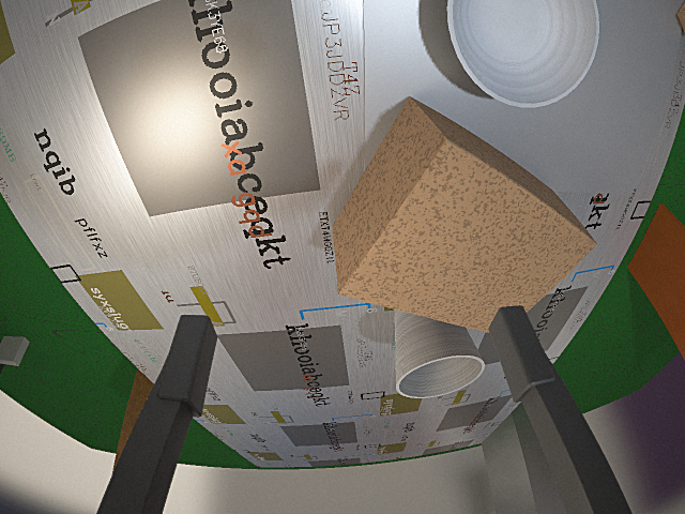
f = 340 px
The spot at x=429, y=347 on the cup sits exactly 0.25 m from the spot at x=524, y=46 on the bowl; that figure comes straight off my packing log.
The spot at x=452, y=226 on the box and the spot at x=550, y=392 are 0.13 m apart.
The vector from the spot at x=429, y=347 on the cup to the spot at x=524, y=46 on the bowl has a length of 0.25 m.
